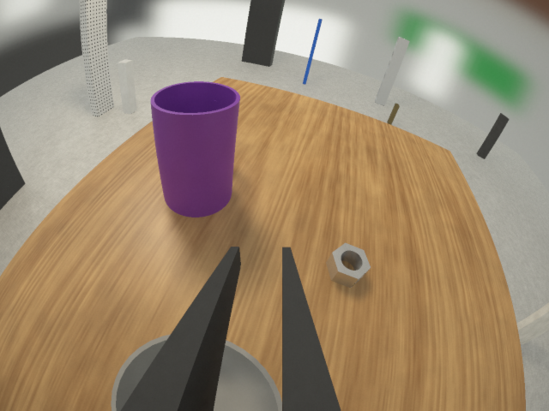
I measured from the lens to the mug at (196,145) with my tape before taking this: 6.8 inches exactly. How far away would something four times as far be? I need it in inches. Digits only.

27.2

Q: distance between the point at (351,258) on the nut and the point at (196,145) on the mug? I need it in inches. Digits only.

6.4

